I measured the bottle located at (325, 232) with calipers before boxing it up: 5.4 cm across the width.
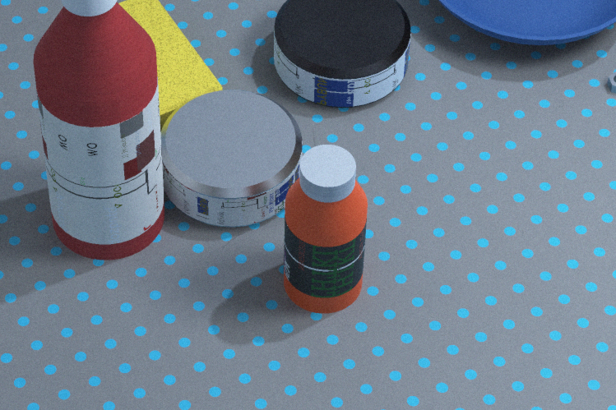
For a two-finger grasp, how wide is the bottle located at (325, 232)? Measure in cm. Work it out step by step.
Actual size ~ 5.4 cm (as stated)
No estimate is needed, so the answer is 5.4 cm.
